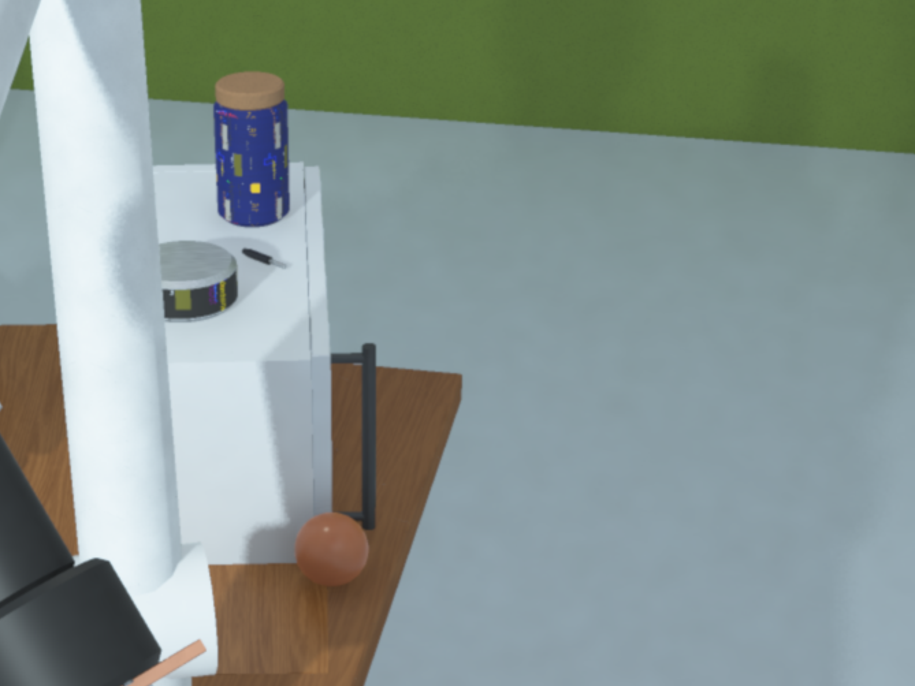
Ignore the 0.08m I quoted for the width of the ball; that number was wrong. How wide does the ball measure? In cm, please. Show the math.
Distance ≈ 144.9 cm
Edge pixels: (294, 549), (367, 549)
Span in the image = 367 - 294 = 73 px
Focal length ≈ 1920 px
Real span = distance · span in the image / focal length = 144.9 · 73 / 1920 = 5.5 cm
